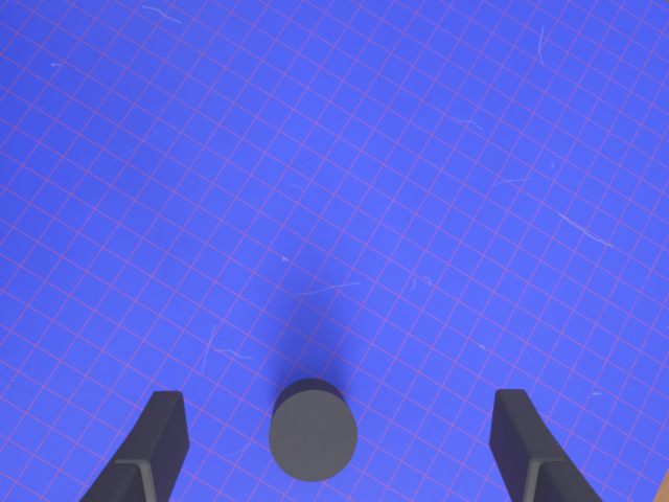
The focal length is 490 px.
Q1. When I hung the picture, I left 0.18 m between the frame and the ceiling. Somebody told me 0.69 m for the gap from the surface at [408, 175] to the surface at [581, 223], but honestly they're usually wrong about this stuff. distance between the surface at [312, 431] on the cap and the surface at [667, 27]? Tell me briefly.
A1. Just about 0.203 m.

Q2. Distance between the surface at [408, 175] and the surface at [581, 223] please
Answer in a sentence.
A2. They're about 0.067 m apart.

